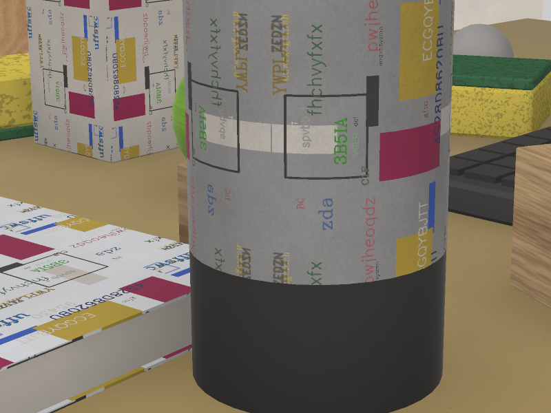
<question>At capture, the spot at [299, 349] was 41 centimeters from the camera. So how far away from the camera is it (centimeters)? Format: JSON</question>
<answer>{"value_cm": 41}</answer>
